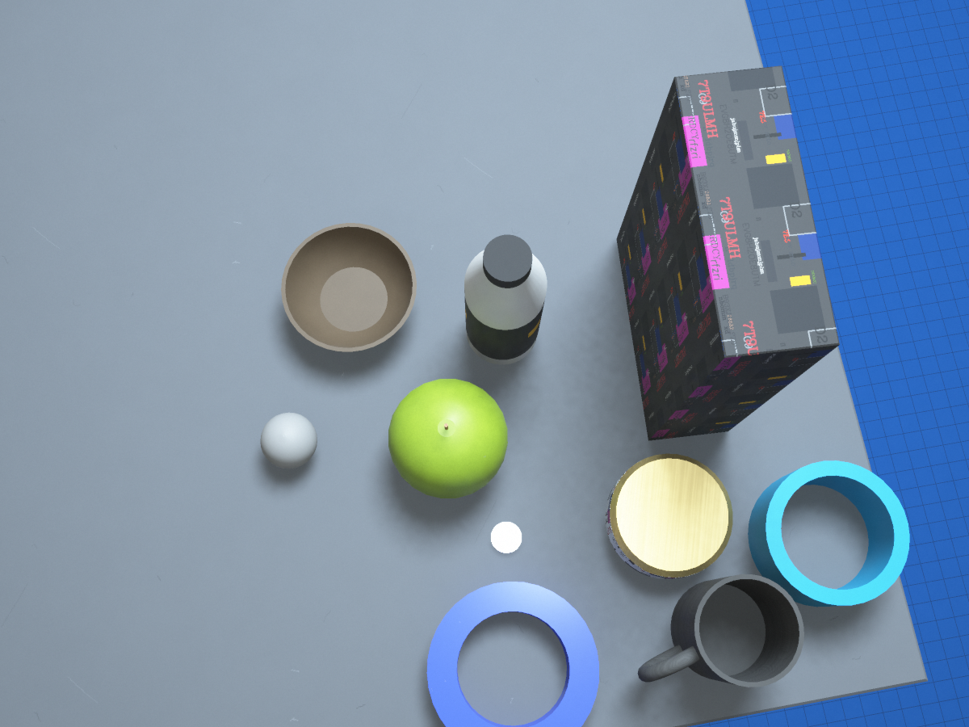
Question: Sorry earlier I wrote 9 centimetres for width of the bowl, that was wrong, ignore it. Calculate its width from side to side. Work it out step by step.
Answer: Depth ≈ 76.3 cm
Edge pixels: (302, 334), (396, 240)
Apparent size = √((396 - 302)² + (334 - 240)²) = 133 px
Focal length ≈ 1050 px
Actual size = depth × apparent size / focal length = 76.3 × 133 / 1050 = 9.7 cm
